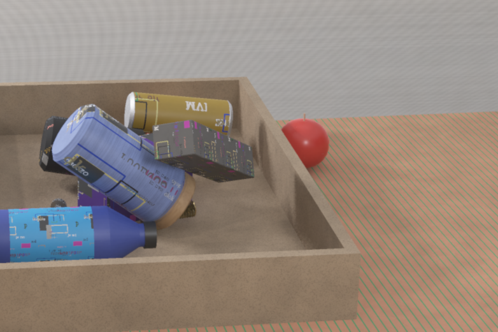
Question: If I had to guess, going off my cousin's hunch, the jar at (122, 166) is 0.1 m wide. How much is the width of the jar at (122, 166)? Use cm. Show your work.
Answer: Distance: about 159.4 cm
Opposite edges: (105, 195), (143, 139)
Size in pixels = sqrt((143 - 105)^2 + (195 - 139)^2) = 68 px
Focal length: about 1450 px
Physical size = distance * size in pixels / focal length = 159.4 * 68 / 1450 = 7.5 cm
